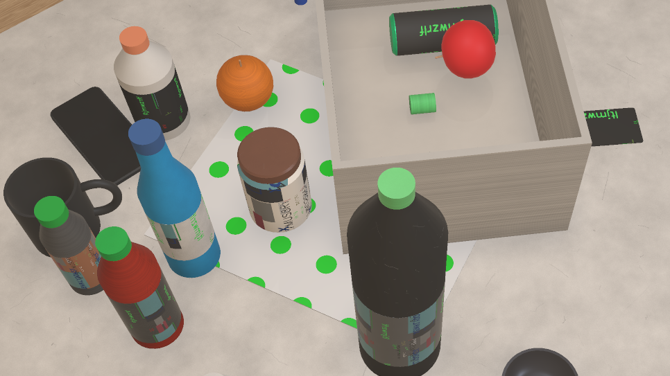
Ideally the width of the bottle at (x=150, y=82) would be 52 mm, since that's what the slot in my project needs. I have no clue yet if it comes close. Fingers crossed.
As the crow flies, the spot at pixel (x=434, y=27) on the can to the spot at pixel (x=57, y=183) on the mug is 485 mm.
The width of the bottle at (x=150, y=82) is 64 mm.
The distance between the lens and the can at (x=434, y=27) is 1182 mm.
